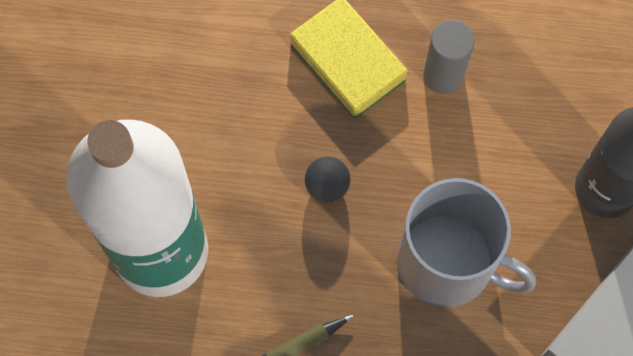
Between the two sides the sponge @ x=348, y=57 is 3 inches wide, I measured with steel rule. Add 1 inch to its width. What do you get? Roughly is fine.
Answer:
4 inches
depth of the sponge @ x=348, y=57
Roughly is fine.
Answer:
around 51 inches
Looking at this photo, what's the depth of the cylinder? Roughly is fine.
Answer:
around 49 inches
